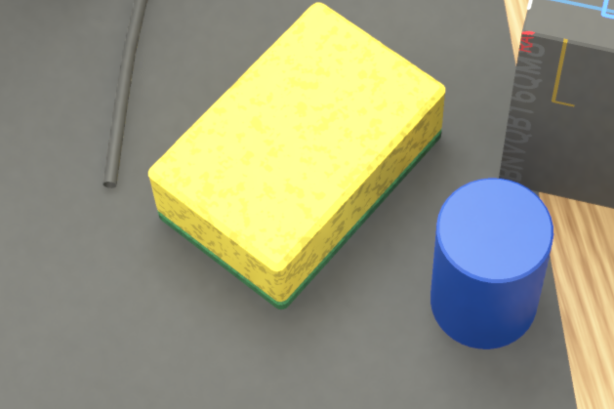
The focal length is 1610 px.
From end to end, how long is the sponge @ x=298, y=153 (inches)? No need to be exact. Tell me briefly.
Maybe 4 inches.
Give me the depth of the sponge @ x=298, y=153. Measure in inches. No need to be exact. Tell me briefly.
It's roughly 22 inches from the lens.
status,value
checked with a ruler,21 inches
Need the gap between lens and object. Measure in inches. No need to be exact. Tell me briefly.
I'll go with the given 21 inches.
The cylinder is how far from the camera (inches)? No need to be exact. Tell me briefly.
The depth is 19 inches.
